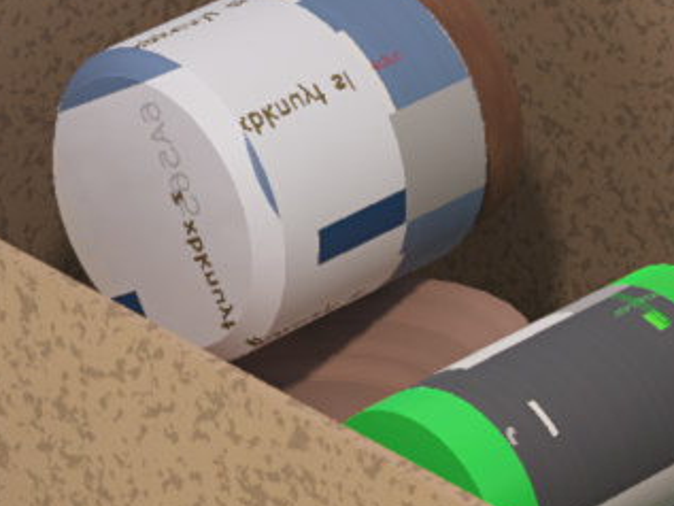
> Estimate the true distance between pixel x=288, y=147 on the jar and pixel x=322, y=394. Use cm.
Just about 8 centimetres.
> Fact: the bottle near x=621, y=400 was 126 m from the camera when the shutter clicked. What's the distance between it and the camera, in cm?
It looks closer to 126 centimetres, so I'd double-check that 126 m.
